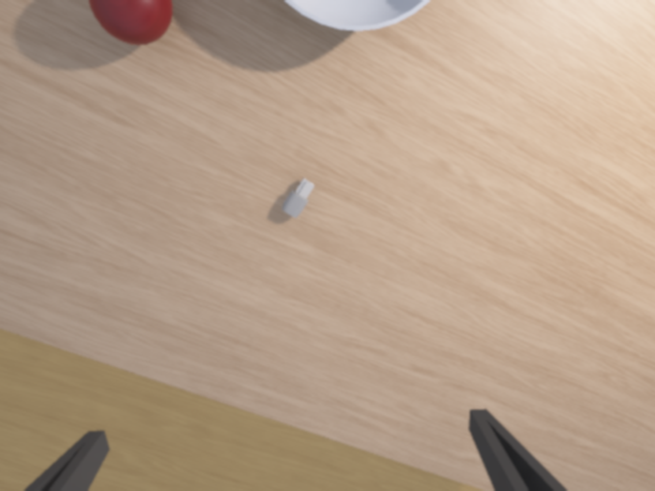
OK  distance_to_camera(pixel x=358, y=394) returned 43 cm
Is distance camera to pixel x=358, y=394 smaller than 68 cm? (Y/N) Y
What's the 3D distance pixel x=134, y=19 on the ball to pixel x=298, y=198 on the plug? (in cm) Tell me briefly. Straight line: 16.7 cm.
